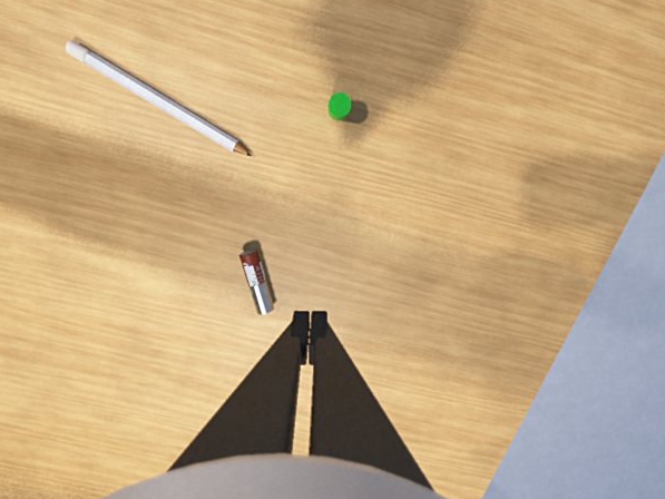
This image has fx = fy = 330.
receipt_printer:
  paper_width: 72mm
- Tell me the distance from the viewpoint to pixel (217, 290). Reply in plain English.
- 269mm, roughly.
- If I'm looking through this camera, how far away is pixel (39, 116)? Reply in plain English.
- Depth: 230mm.
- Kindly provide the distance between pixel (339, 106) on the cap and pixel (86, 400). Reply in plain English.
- ~330mm
